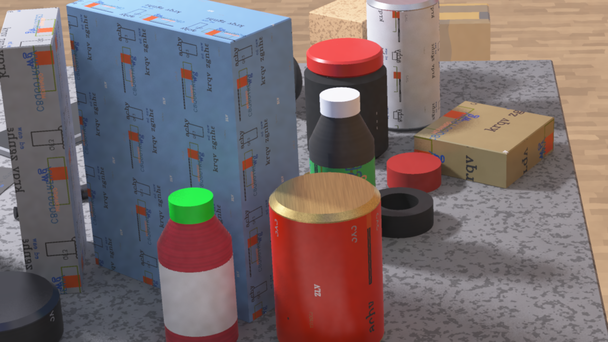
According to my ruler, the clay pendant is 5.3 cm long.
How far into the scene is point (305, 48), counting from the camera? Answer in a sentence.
Its depth is about 414.5 cm.

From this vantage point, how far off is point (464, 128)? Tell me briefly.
125 cm, roughly.

